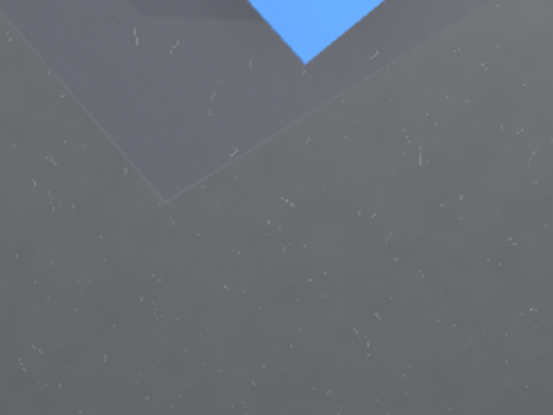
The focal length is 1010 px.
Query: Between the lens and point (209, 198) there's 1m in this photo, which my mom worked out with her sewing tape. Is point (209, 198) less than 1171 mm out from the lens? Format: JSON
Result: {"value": true}
